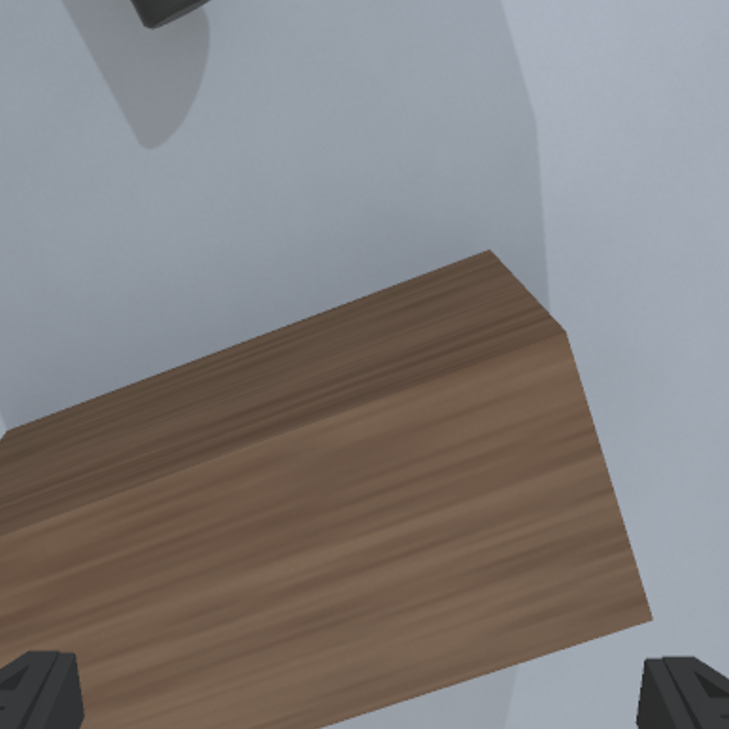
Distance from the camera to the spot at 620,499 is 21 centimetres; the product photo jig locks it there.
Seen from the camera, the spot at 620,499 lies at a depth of 21 centimetres.
